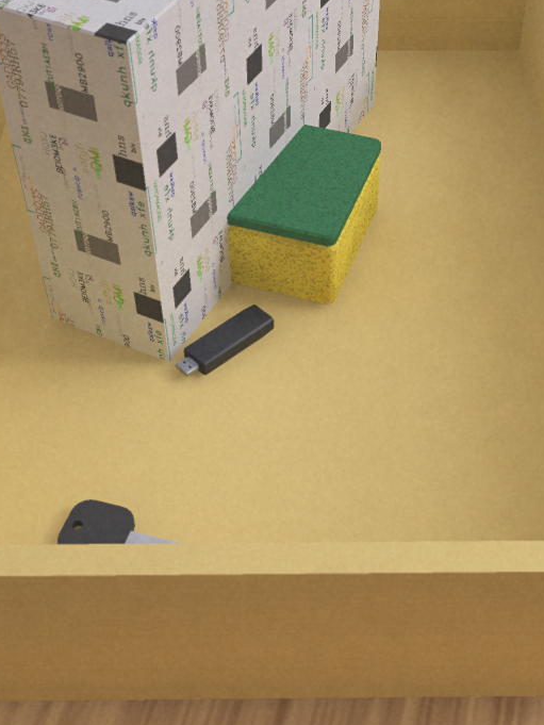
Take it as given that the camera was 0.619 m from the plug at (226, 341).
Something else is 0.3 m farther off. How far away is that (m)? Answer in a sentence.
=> Going by the figure you gave, it's 0.919 m.
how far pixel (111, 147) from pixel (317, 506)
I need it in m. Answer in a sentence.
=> I get 0.201 m.
